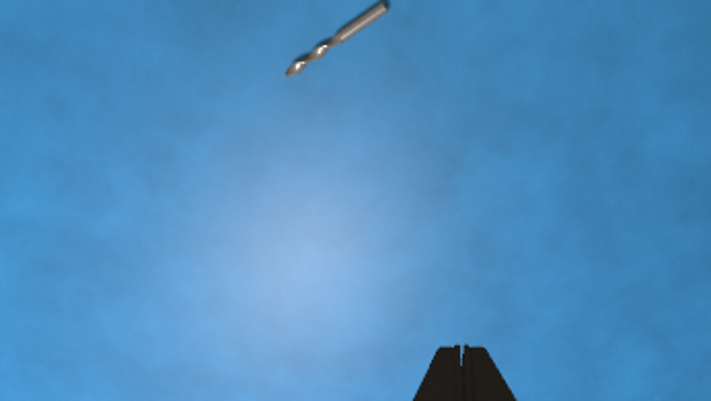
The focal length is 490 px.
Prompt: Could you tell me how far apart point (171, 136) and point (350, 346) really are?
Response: 186 mm.

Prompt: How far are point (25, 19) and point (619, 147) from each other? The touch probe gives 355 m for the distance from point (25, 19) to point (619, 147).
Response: I think there's been a mix-up: it looks like 355 mm, not 355 m.

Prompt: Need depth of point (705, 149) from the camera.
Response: 283 mm.

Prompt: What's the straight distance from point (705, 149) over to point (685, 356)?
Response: 164 mm.

